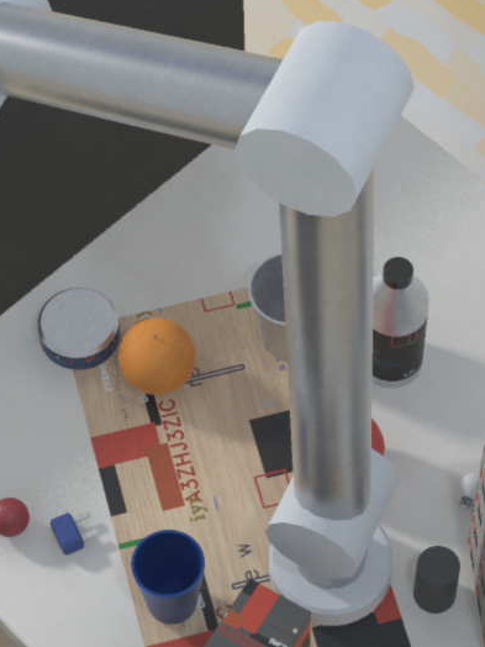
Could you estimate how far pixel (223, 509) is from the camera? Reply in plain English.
Its depth is about 2.26 m.
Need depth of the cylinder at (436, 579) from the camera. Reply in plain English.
Roughly 2.15 m from the viewpoint.
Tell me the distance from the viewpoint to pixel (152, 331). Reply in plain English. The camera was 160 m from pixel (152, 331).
About 2.28 m, going by the photo. Is 160 m a typo?
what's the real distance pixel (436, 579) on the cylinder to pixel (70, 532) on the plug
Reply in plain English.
Just about 0.37 m.
